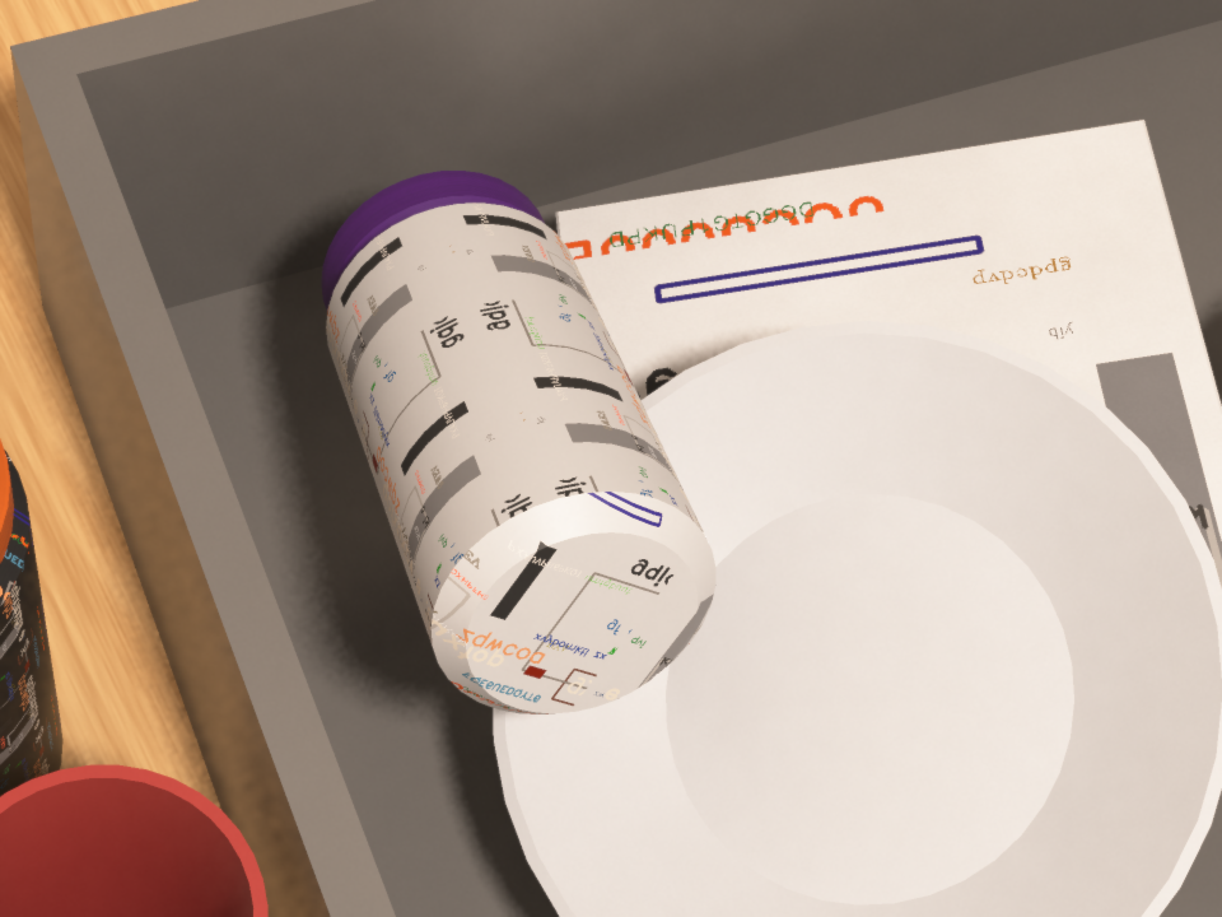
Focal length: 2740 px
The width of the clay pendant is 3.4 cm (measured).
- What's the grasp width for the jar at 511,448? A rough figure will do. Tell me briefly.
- 6 cm wide.
